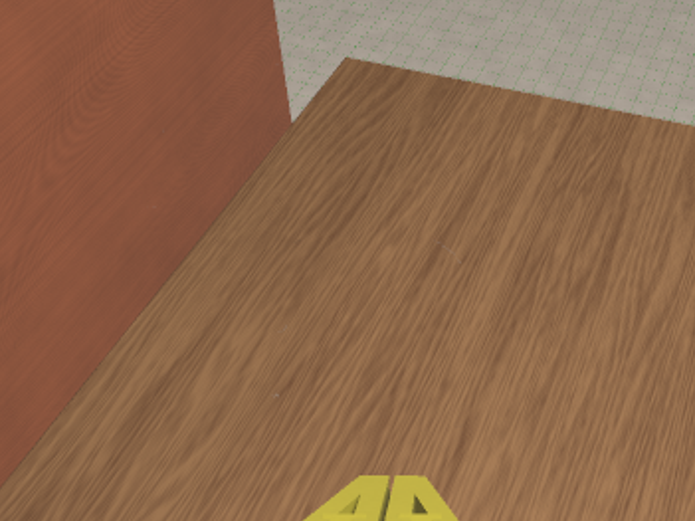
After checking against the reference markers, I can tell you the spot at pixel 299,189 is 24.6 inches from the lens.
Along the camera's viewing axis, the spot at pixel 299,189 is 24.6 inches out.
